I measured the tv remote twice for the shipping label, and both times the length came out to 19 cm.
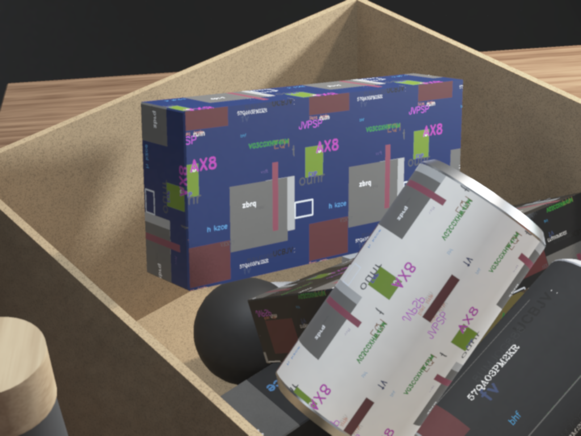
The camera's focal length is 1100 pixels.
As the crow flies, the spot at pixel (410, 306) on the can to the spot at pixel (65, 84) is 63 cm.
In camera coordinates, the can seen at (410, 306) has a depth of 46 cm.
